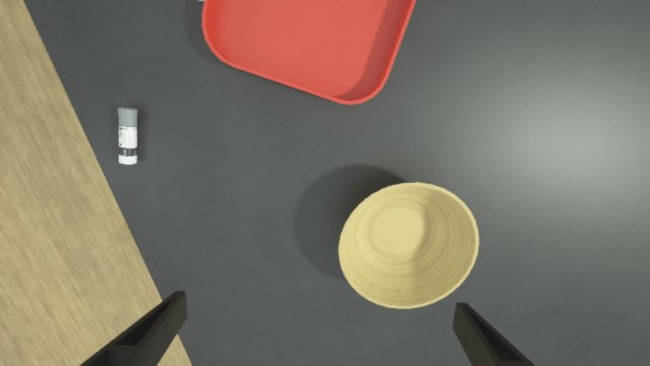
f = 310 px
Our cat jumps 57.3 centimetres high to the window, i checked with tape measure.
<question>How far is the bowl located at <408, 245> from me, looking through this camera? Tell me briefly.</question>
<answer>Close to 32.5 centimetres.</answer>
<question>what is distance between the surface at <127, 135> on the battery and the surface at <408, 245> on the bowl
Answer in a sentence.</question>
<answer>They're about 28.8 centimetres apart.</answer>
